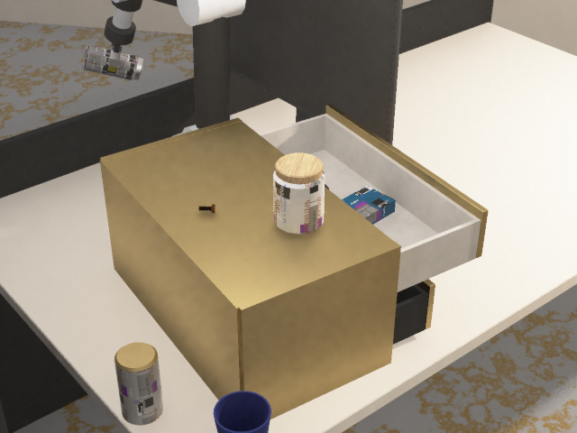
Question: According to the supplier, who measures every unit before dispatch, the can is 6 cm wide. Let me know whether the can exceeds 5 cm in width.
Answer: yep

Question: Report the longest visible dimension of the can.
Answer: 12 cm end to end.

